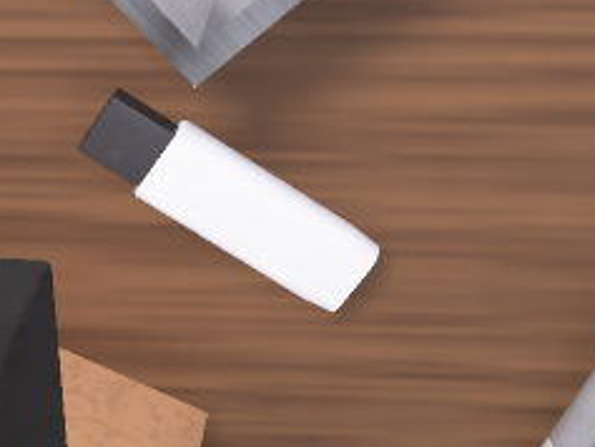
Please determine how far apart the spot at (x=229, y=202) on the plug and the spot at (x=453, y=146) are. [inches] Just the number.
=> 1.5
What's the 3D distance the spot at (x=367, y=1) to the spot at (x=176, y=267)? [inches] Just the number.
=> 2.4
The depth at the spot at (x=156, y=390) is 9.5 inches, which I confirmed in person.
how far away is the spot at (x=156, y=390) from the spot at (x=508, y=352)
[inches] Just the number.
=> 2.6
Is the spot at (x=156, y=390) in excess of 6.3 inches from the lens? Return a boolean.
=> true
